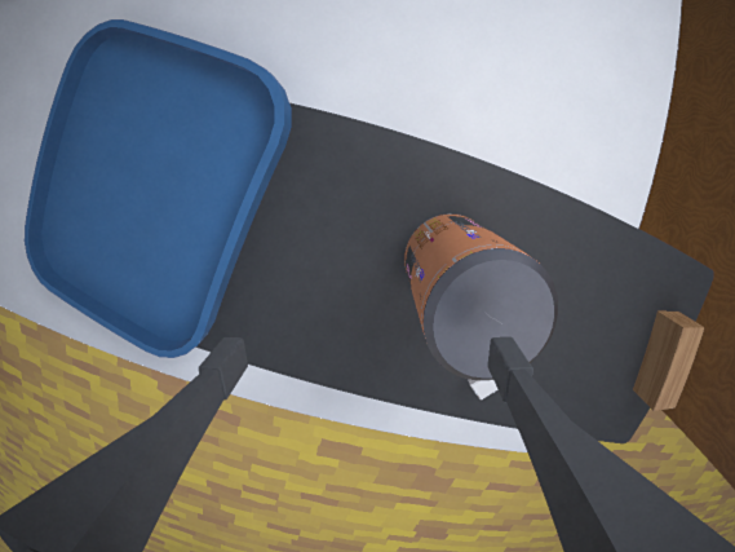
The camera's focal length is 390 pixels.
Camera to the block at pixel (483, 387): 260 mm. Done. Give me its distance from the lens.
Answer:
260 mm
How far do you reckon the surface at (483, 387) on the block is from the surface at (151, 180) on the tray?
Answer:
275 mm
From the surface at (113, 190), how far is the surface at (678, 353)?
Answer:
444 mm
